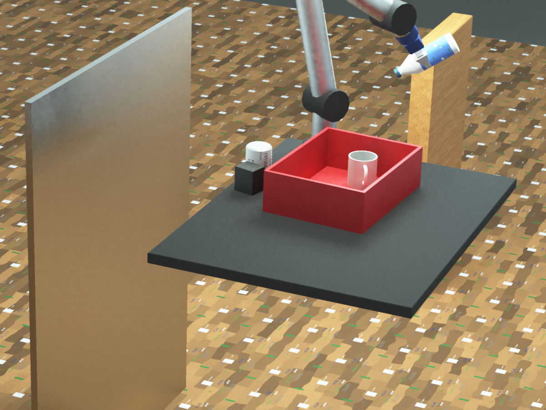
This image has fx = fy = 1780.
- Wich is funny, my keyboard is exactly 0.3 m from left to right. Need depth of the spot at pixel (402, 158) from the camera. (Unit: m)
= 5.08
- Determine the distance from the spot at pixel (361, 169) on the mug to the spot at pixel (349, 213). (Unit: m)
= 0.29
